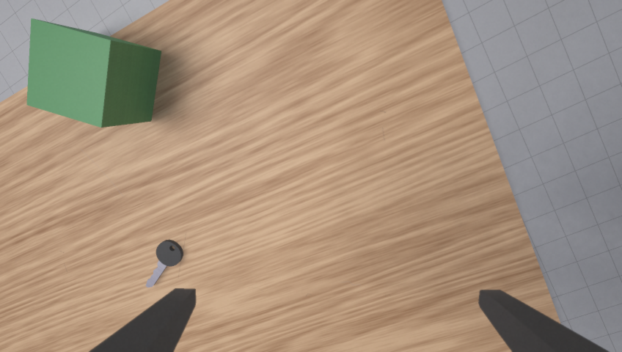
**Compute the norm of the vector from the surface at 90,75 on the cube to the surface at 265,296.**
0.168 m.

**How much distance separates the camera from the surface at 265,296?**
0.244 m.

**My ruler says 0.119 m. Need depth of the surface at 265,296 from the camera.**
0.119 m.

